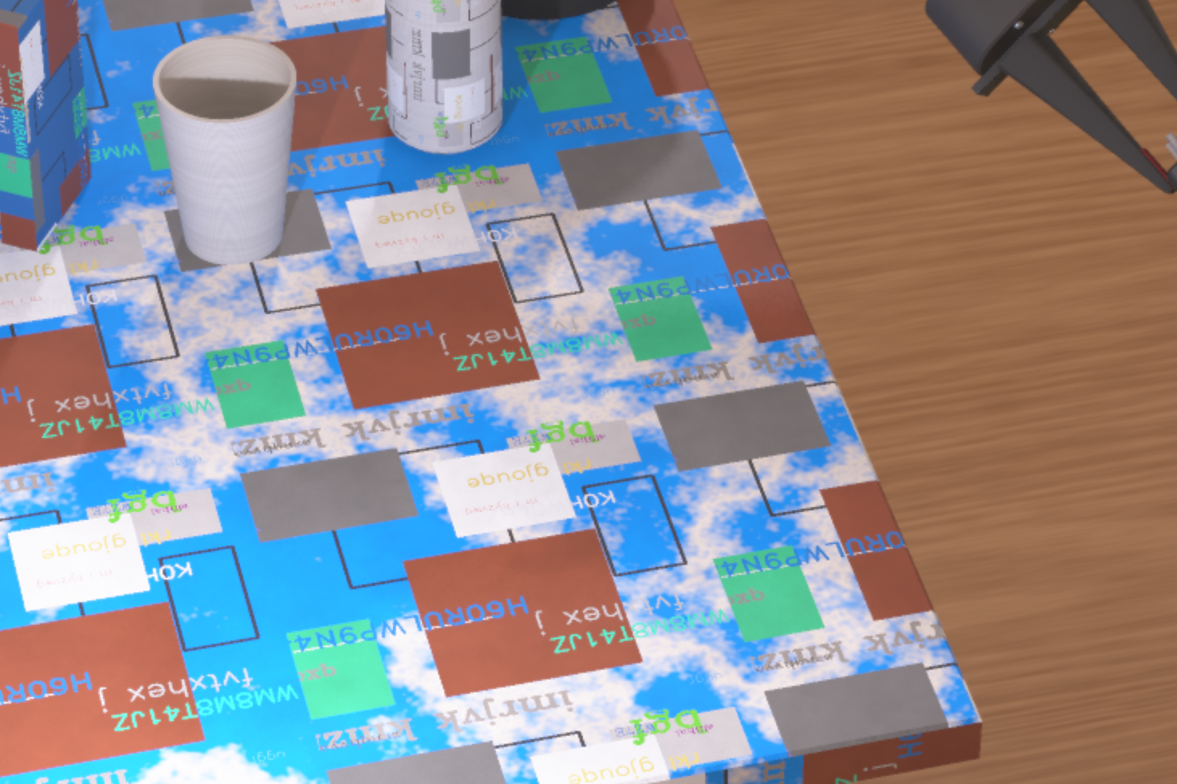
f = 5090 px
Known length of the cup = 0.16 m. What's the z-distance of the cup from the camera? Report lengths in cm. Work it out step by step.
Physical size = 16.0 cm (from the question)
Edge pixels: (224, 36), (224, 263)
Size in the image = 263 - 36 = 227 px
Depth = focal length * physical size / size in the image = 5090 * 16.0 / 227 = 358.8 cm
